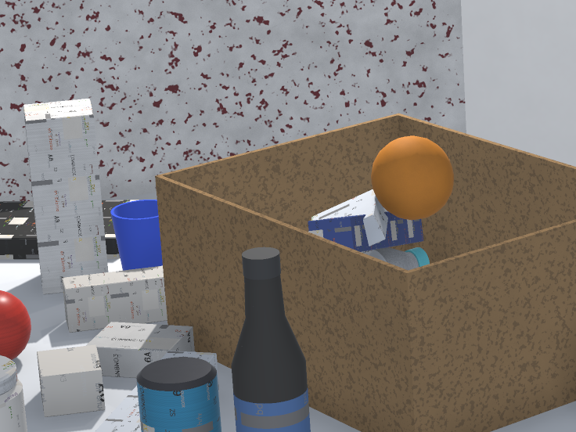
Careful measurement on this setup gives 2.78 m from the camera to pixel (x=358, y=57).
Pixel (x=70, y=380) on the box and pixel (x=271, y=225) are 0.23 m apart.
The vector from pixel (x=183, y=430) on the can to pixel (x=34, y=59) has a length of 0.91 m.
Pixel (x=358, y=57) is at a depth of 2.78 m.
